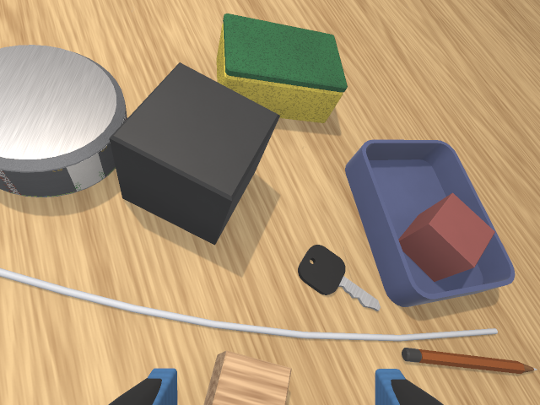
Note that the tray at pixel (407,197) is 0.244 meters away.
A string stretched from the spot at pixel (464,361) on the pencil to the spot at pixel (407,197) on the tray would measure 0.108 meters.
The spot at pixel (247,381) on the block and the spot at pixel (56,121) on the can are 0.148 meters apart.
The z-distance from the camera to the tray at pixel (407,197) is 0.244 meters.
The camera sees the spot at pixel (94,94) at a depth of 0.175 meters.
